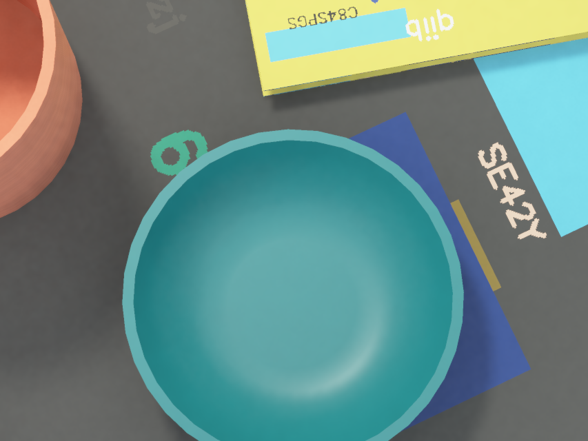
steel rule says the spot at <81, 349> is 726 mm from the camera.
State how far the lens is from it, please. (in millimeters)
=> 726 mm
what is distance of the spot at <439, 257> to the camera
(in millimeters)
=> 704 mm
